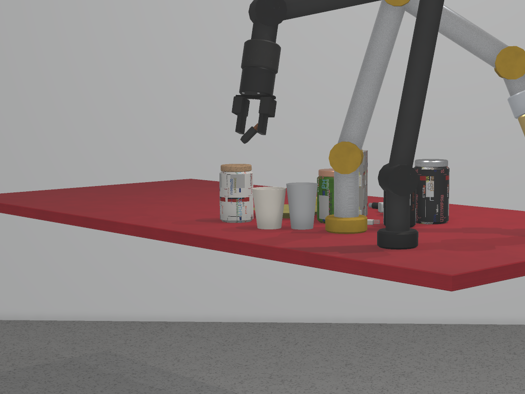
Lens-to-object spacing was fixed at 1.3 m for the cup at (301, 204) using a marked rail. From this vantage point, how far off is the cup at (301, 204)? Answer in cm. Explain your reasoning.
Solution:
Distance from the camera = 130.0 cm, as given
No estimate is needed, so the answer is 130.0 cm.
